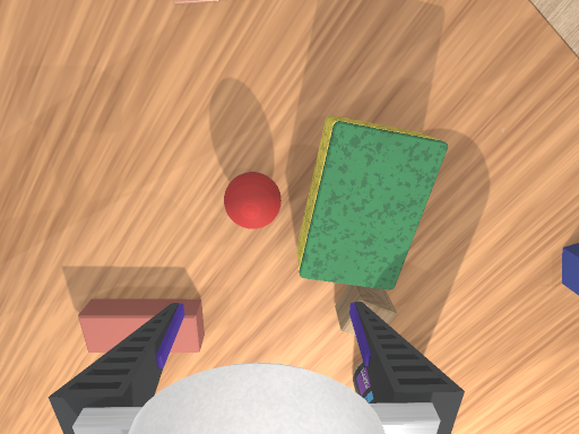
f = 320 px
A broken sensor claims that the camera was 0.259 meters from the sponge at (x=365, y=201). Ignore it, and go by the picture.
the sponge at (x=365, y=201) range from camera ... 0.206 meters
